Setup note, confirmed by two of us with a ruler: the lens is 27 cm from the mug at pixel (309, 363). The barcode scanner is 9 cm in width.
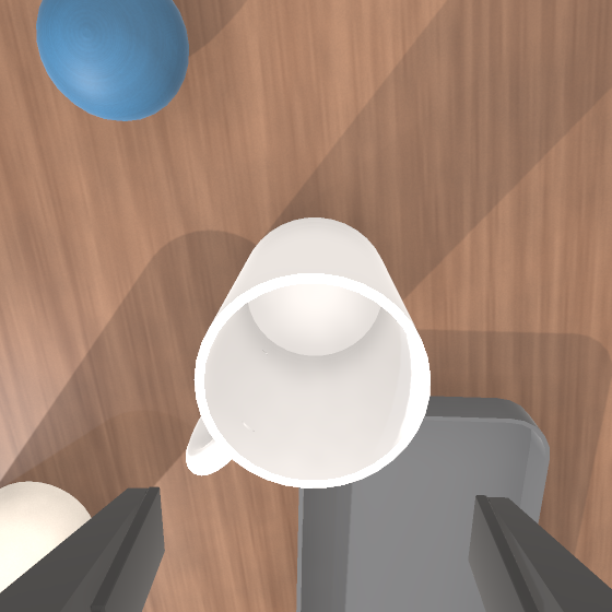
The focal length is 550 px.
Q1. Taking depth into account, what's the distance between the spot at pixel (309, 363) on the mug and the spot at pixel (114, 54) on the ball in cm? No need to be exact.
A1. about 16 cm

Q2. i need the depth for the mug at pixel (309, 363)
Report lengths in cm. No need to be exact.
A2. 27 cm

